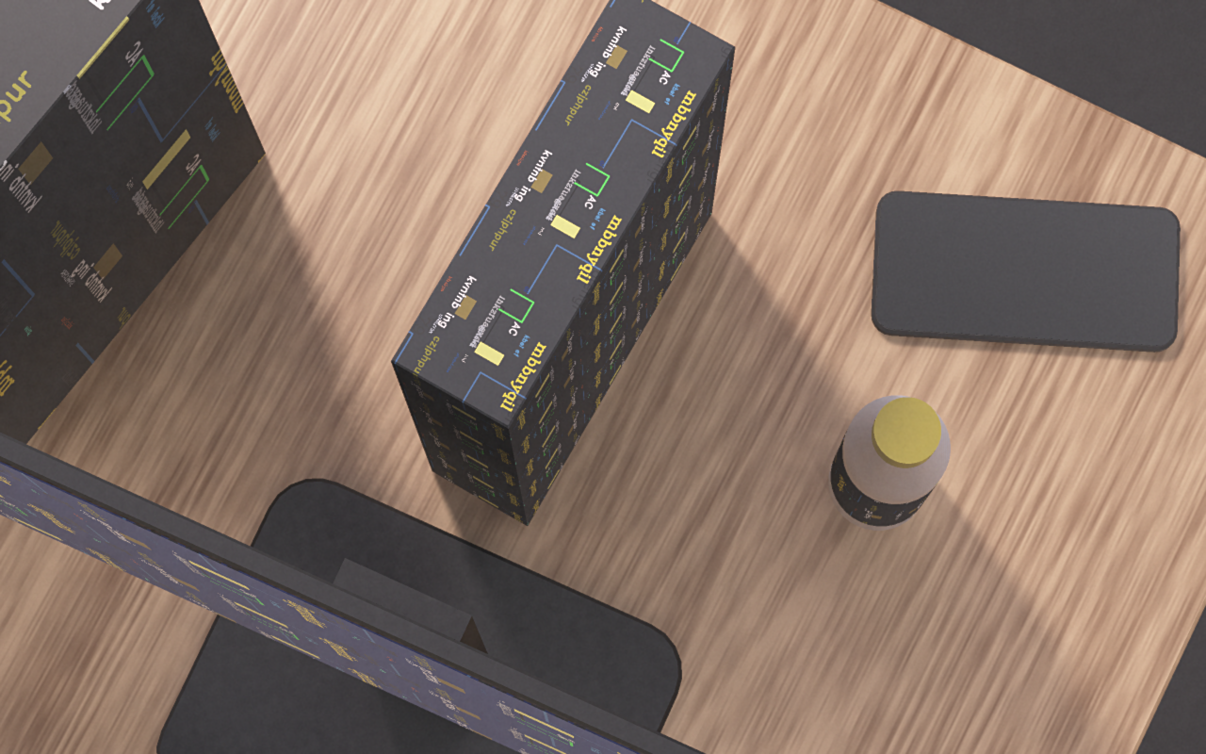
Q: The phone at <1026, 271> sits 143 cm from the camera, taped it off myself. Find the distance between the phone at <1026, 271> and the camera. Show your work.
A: Depth = 143.0 cm, as given
No estimate is needed, so the answer is 143.0 cm.
